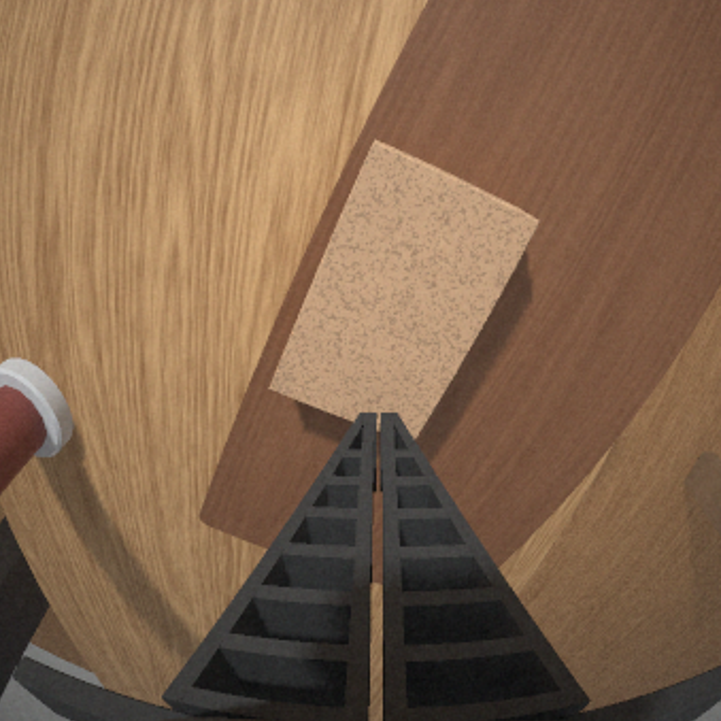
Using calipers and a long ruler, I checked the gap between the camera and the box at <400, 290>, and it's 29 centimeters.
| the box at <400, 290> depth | 29 centimeters. |
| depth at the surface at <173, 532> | 51 centimeters. |
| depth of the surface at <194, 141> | 30 centimeters. |
